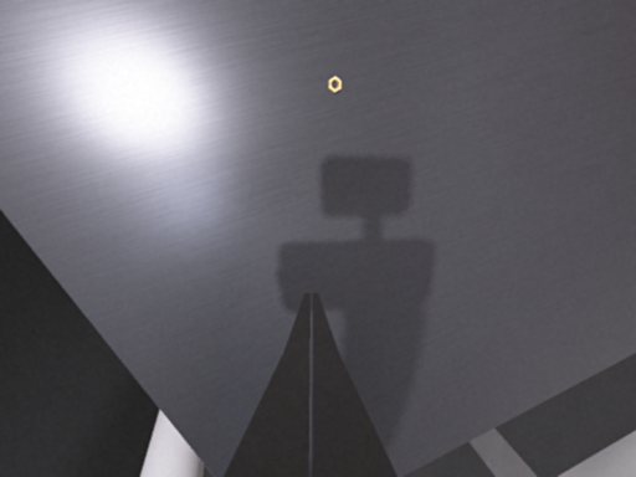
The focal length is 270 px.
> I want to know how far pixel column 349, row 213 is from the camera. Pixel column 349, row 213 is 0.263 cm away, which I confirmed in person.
It looks closer to 0.263 meters, so I'd double-check that 0.263 cm.
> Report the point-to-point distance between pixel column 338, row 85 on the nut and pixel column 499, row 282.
0.326 meters
